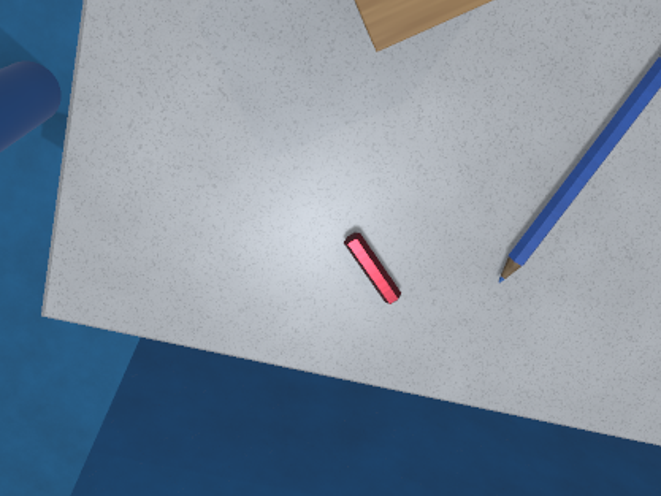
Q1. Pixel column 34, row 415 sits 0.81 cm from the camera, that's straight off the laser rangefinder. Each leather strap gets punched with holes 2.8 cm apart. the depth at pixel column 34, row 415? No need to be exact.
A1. Roughly 132 cm. The 0.81 cm figure must have the wrong number or unit.

